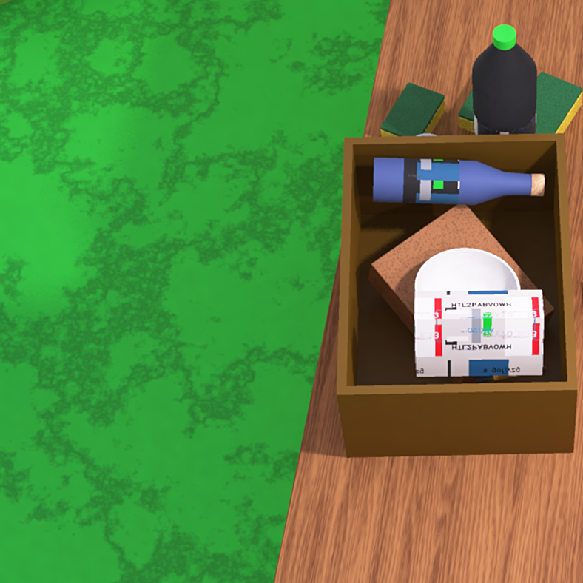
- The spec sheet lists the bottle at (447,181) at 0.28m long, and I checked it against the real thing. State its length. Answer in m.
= 0.28
